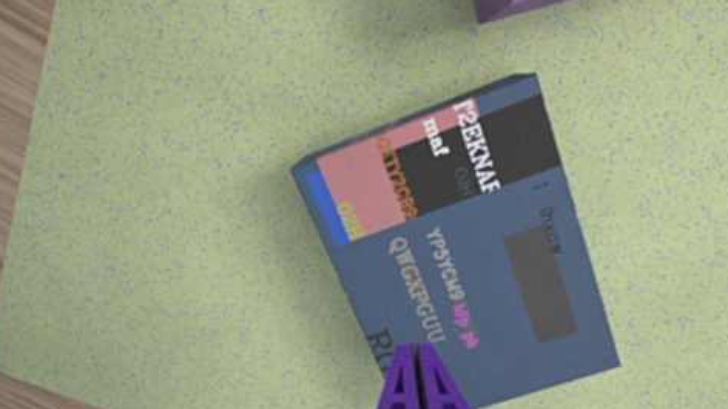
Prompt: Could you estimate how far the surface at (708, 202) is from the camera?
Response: 0.227 m.

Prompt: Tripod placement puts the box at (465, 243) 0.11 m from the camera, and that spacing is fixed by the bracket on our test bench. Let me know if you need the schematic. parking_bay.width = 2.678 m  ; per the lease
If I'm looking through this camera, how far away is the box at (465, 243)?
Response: 0.11 m.

